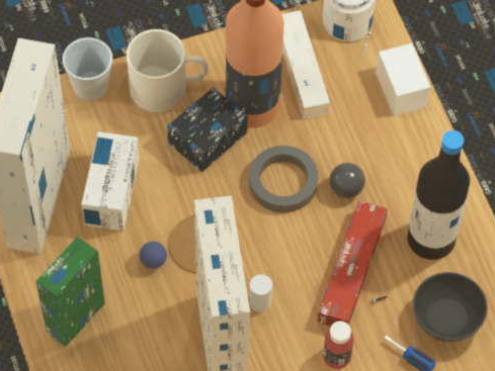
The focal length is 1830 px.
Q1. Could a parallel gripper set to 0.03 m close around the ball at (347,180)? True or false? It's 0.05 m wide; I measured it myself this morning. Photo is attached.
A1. False.

